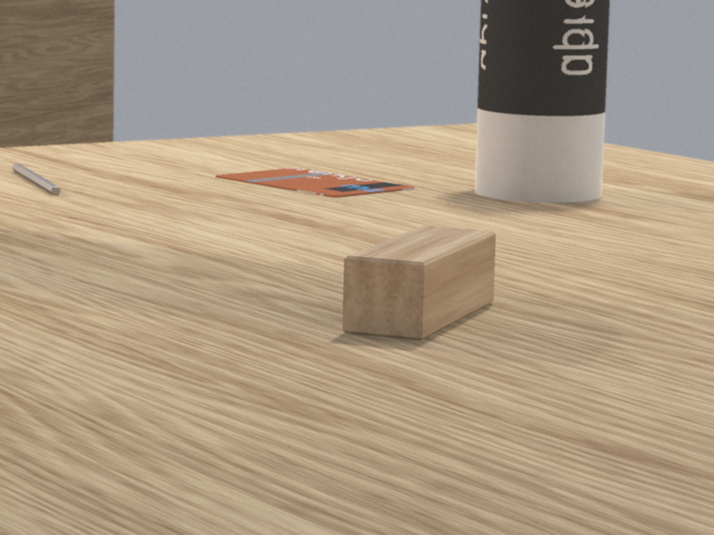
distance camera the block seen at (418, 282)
82.3 cm.
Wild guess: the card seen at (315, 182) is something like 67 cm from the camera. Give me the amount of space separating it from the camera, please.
119.9 cm.
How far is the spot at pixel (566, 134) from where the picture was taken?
115.3 cm.
